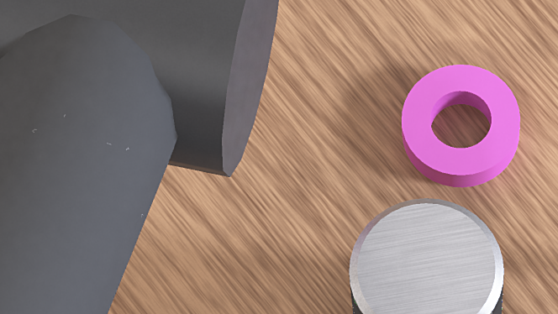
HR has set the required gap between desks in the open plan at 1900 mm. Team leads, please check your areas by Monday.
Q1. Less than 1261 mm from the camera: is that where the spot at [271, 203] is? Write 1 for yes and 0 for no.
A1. 0

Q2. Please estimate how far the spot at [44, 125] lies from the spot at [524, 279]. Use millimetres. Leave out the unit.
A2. 488

